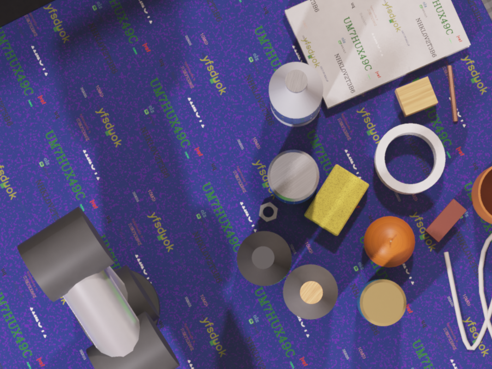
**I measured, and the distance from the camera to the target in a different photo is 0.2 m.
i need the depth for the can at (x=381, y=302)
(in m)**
About 2.77 m

